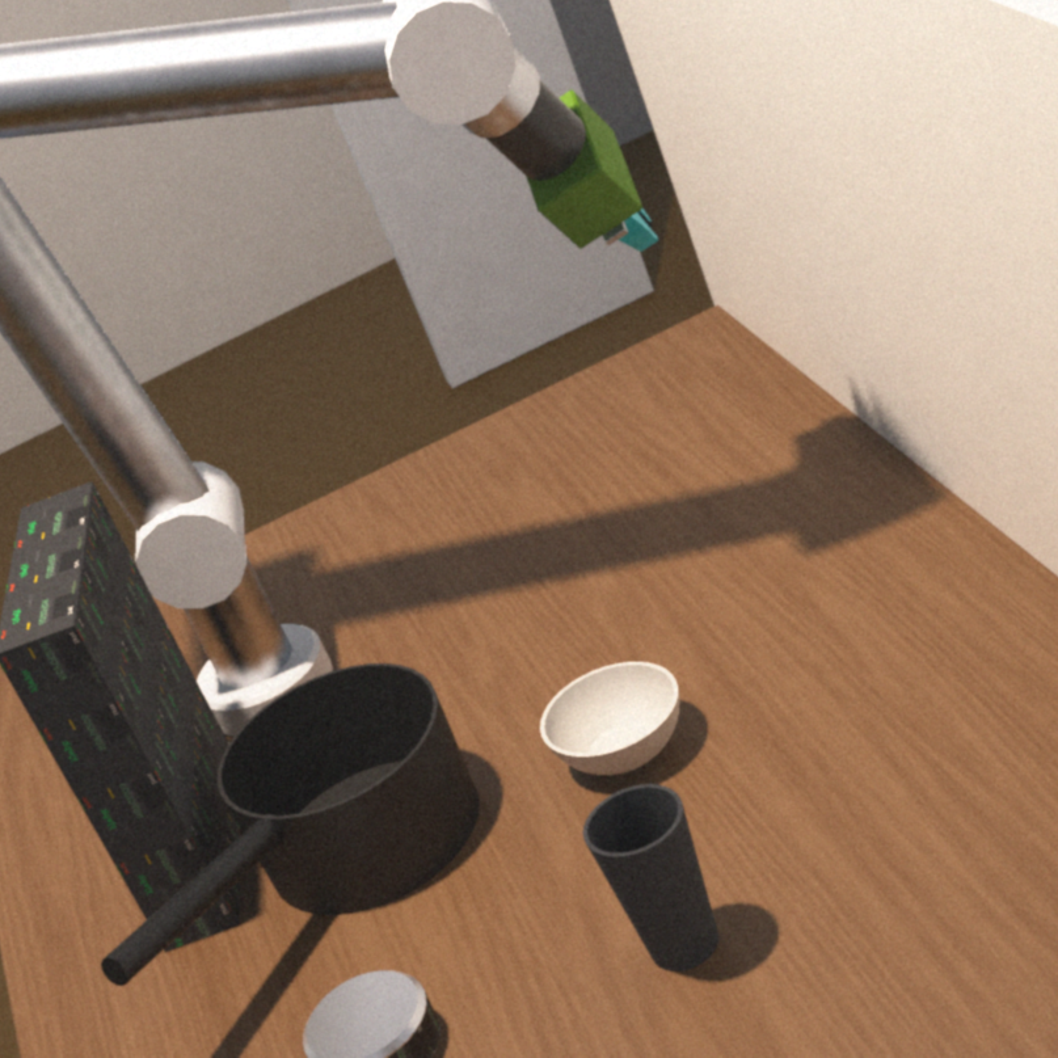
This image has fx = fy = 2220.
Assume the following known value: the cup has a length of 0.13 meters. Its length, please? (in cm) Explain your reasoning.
Actual size ≈ 13.0 cm (from the question)
Answer: 13.0 cm
